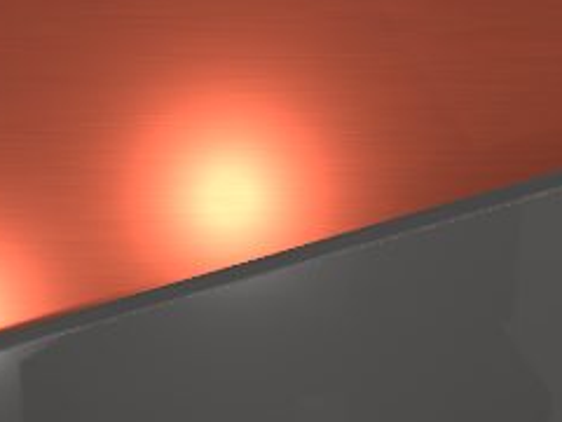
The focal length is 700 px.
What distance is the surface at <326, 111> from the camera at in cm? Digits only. 11.5
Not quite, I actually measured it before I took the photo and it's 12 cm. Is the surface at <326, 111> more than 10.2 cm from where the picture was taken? Yep.
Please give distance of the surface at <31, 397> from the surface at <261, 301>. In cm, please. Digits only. 4.1
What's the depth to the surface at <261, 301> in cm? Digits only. 11.3
